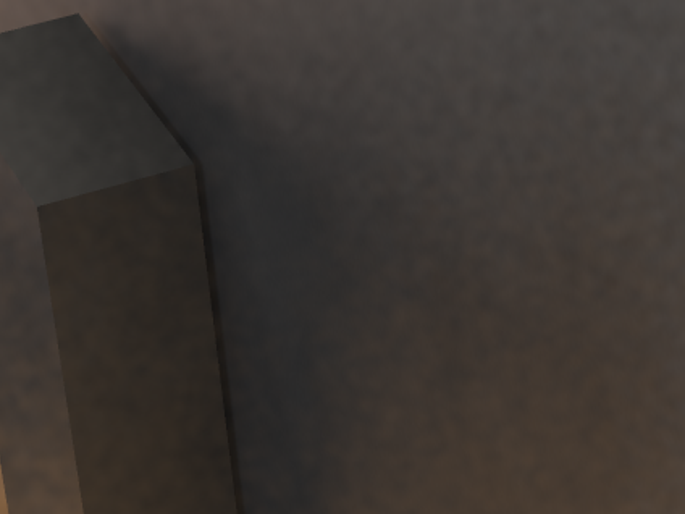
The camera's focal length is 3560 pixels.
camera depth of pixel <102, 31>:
58 centimetres
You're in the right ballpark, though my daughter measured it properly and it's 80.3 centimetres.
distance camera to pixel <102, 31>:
80.3 centimetres
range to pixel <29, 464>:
82.6 centimetres
